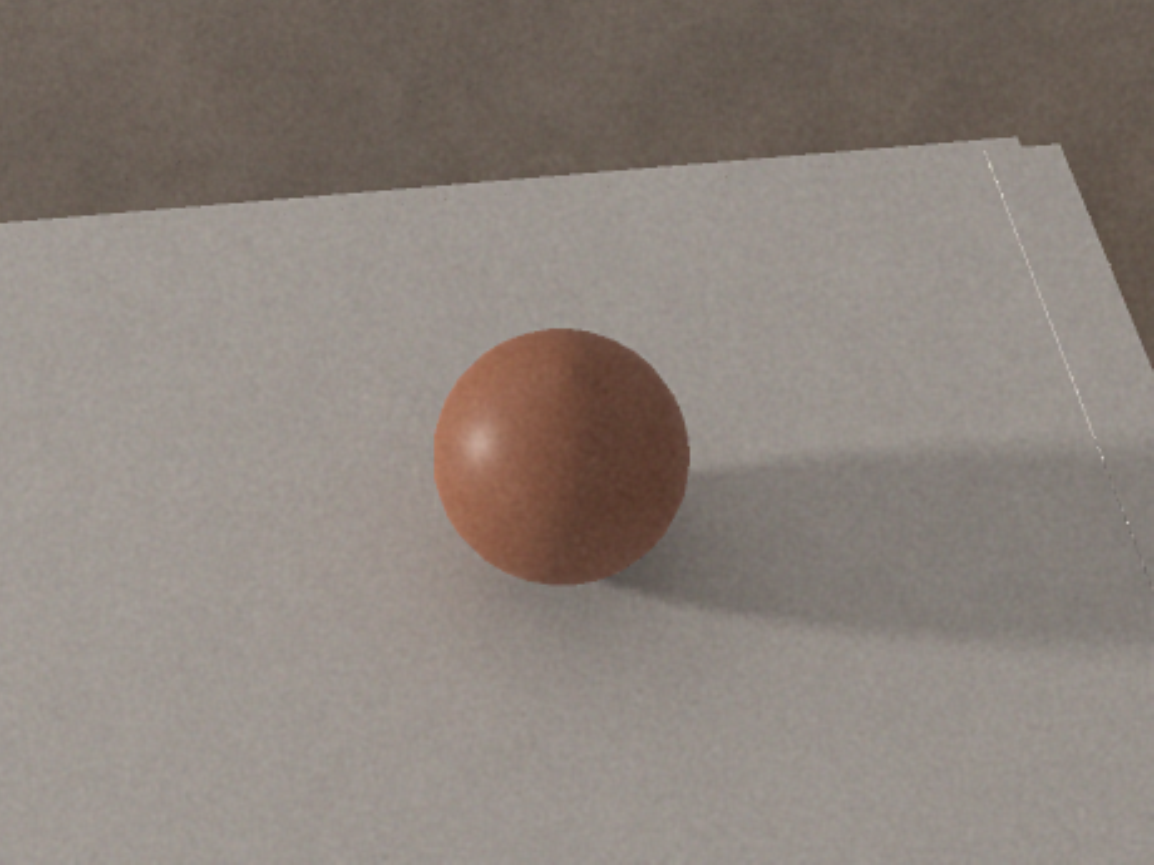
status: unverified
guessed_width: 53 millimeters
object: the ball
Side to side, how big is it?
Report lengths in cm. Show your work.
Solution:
Distance ≈ 45.6 cm
Opposite edges: (435, 456), (688, 456)
Size in pixels = 688 − 435 = 253 px
Focal length ≈ 2790 px
Real size = distance × size in pixels ÷ focal length = 45.6 × 253 ÷ 2790 = 4.1 cm
